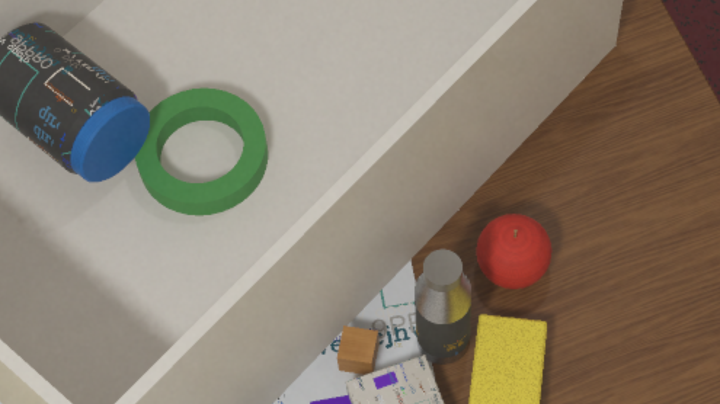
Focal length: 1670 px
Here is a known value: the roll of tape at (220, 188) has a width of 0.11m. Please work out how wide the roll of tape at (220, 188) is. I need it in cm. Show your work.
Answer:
True span ≈ 11.0 cm (your figure)
There's nothing to calculate: the width is 11.0 cm.
